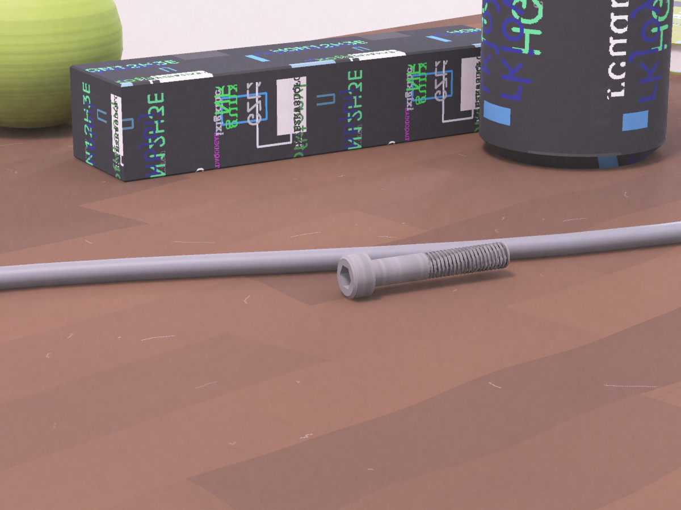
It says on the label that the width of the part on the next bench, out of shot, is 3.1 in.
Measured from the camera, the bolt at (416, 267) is 19.7 in away.
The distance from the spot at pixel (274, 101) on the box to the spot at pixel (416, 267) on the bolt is 6.5 in.
